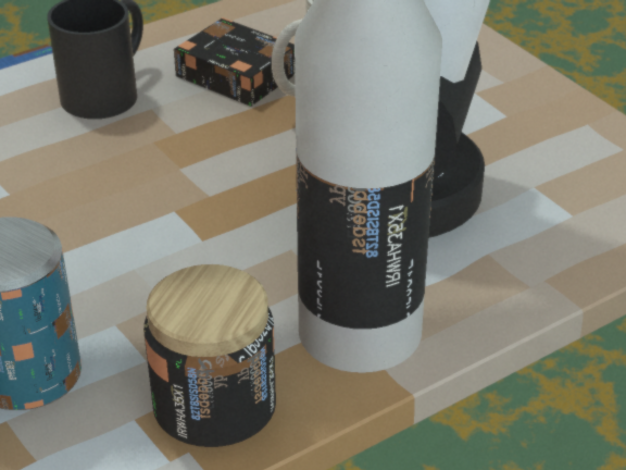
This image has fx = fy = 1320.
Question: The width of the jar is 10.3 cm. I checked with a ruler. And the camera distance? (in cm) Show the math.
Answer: Actual size ≈ 10.3 cm (given)
Opposite edges: (147, 358), (274, 353)
Apparent size = √((274 − 147)² + (358 − 353)²) = 127 px
Depth = focal length × actual size / apparent size = 1320 × 10.3 / 127 = 107.1 cm
